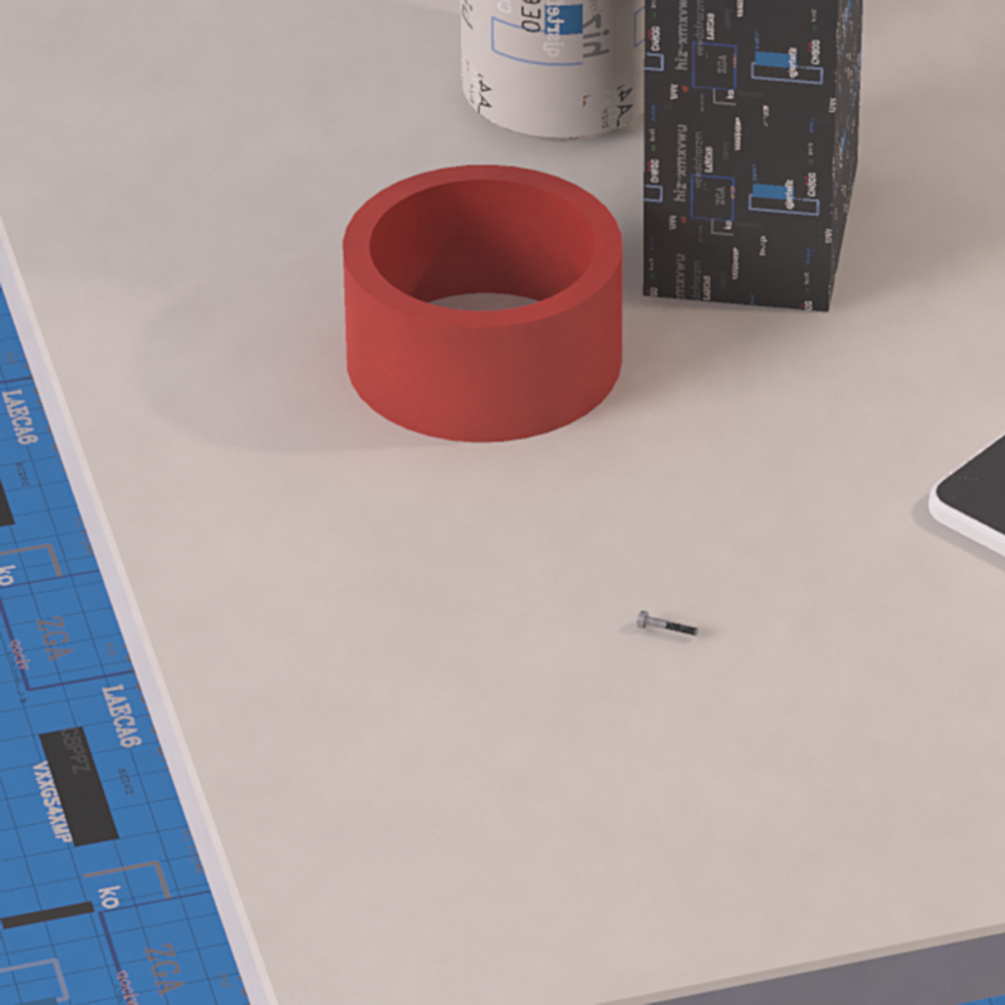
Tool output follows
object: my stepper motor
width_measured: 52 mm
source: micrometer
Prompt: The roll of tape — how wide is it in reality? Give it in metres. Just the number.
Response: 0.09

